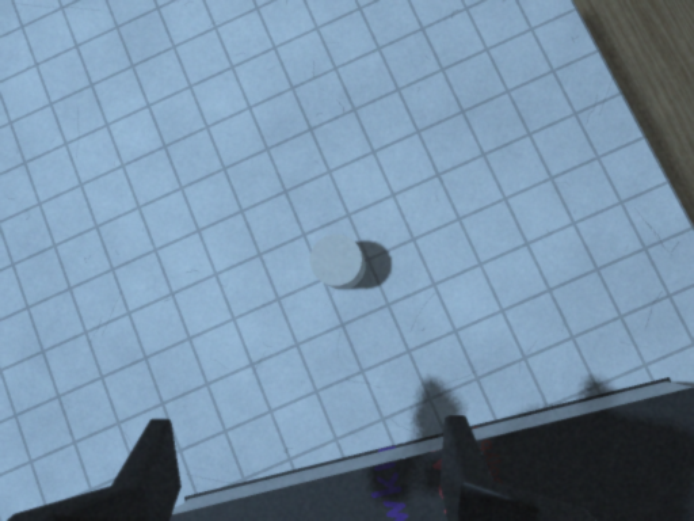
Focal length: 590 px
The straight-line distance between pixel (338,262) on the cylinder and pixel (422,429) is 3.6 inches.
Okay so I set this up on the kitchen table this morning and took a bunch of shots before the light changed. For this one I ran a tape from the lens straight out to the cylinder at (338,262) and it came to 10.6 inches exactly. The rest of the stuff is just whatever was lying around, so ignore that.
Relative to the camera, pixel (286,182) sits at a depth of 12 inches.
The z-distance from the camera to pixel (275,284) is 11.7 inches.
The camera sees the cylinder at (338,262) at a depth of 10.6 inches.
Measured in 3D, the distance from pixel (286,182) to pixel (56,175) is 4.9 inches.
